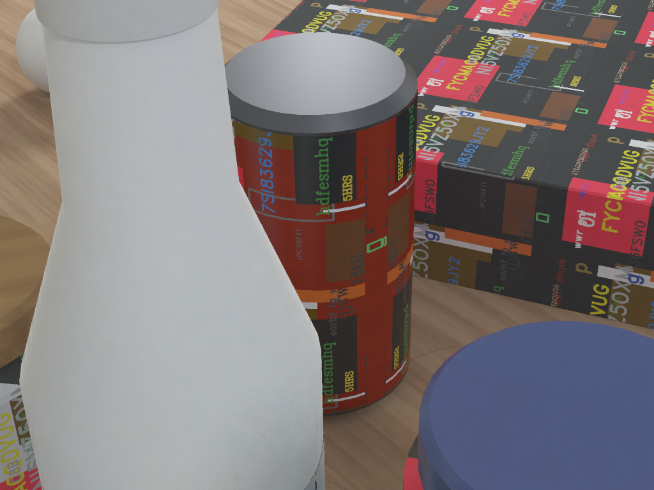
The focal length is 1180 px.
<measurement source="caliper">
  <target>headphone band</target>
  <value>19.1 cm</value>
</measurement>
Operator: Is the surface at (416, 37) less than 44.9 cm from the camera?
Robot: No.
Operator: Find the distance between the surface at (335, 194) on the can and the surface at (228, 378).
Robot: 15.8 cm.
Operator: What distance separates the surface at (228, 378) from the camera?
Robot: 21.2 cm.
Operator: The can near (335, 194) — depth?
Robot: 36.4 cm.
